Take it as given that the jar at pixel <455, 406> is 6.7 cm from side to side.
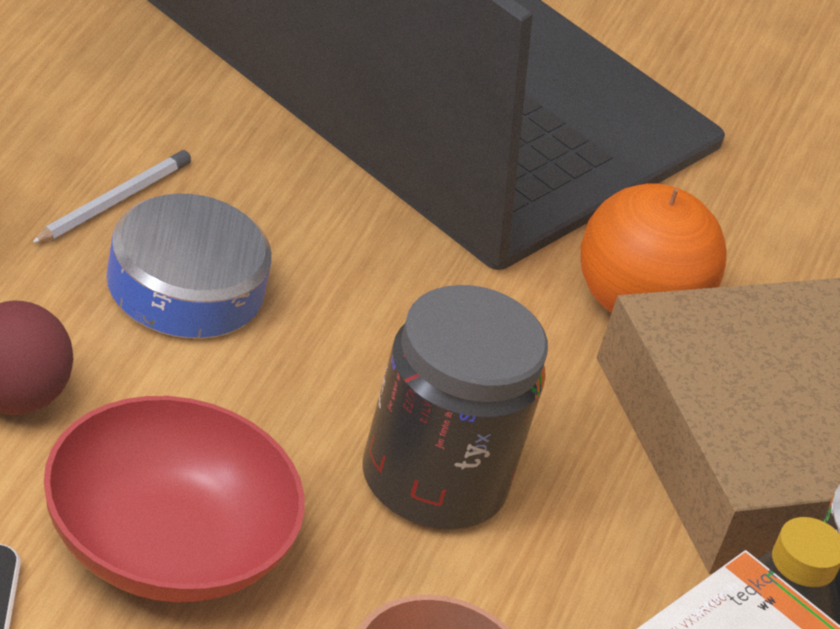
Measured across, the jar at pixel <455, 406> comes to 6.7 cm.
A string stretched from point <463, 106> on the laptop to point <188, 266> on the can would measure 15.3 cm.
